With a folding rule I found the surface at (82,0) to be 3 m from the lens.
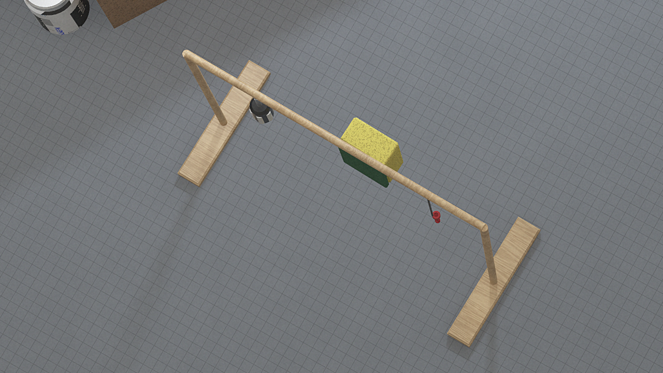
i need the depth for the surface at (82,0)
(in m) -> 3 m
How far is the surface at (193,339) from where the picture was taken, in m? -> Around 2.96 m
